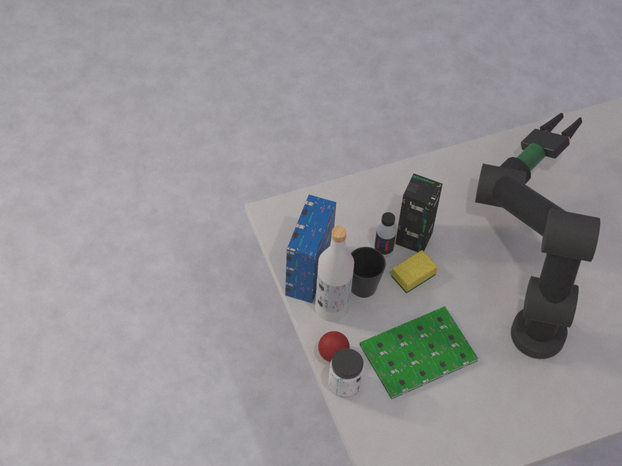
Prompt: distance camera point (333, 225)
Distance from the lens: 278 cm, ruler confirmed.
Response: The answer is 278 cm.

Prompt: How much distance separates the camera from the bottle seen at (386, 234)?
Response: Depth: 279 cm.

